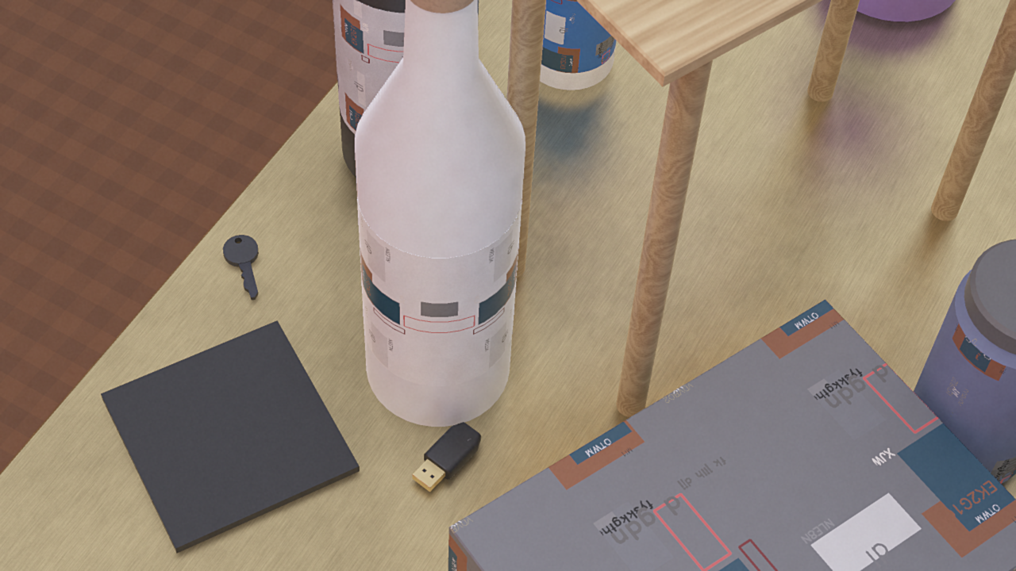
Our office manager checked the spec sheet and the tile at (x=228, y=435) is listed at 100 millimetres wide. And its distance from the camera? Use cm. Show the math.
Physical size ≈ 10.0 cm (as stated)
Edge pixels: (138, 473), (318, 393)
Apparent size = sqrt((318 - 138)^2 + (473 - 393)^2) = 197 px
Focal length ≈ 1790 px
Depth = focal length * physical size / apparent size = 1790 * 10.0 / 197 = 90.9 cm
